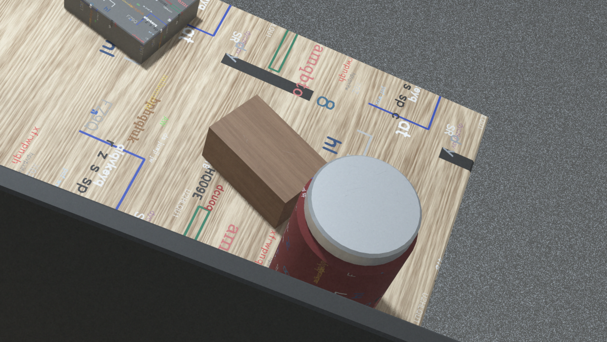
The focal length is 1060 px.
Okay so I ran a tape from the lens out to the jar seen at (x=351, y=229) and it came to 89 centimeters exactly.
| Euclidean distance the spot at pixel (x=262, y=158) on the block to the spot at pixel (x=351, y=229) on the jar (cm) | 21 |
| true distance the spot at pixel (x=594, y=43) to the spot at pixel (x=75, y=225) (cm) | 271.6 |
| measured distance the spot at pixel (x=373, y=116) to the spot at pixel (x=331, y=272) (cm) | 33.5 |
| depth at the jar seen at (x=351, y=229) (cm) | 89 |
